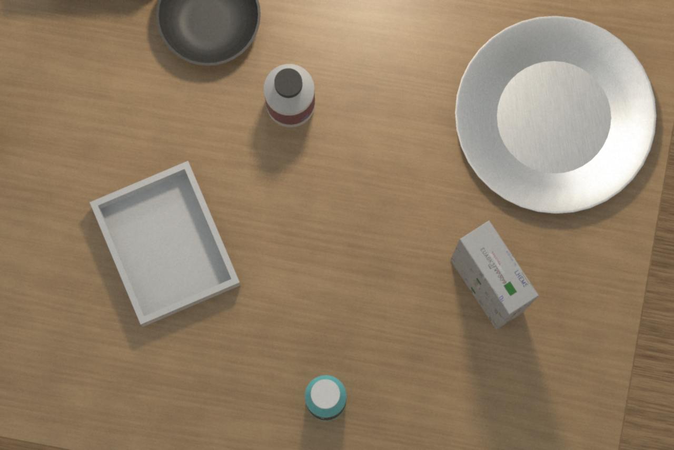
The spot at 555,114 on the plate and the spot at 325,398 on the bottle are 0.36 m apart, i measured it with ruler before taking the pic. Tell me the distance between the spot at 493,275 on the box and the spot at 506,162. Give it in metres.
0.18 m
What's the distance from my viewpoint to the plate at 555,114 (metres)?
The depth is 1.85 m.
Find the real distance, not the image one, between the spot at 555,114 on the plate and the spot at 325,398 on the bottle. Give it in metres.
0.36 m
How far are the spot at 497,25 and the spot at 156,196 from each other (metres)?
It comes to 0.36 m.
